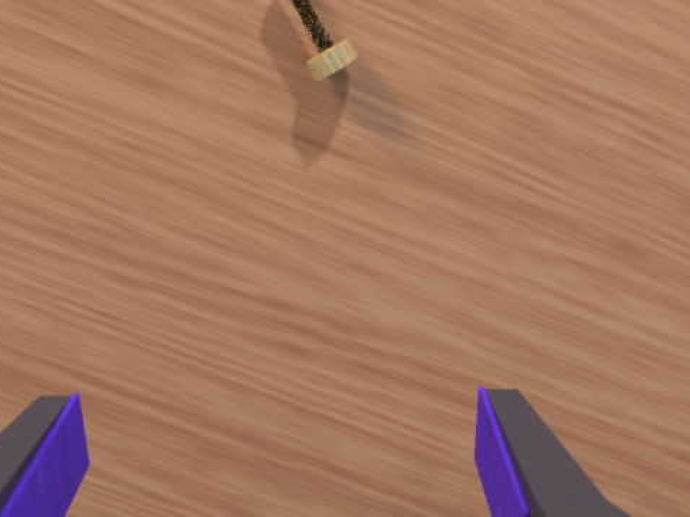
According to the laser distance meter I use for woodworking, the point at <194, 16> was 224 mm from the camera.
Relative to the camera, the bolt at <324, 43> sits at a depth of 218 mm.
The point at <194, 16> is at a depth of 224 mm.
